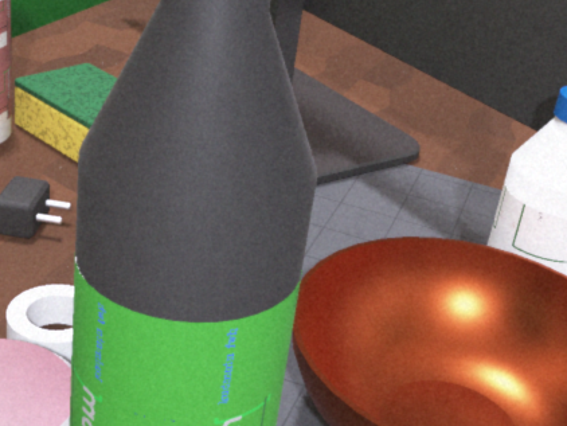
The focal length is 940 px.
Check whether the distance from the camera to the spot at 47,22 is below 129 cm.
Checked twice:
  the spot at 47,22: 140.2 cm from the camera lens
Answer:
No
